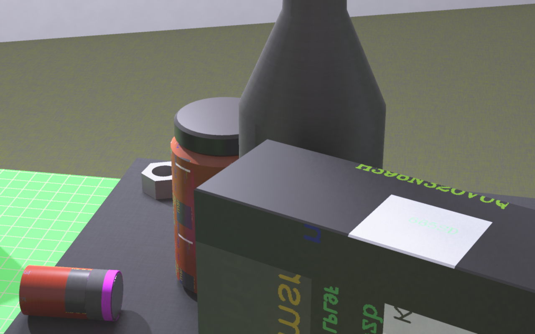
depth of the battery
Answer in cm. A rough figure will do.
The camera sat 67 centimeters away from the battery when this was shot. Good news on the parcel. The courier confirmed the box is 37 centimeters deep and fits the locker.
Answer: 67 centimeters.
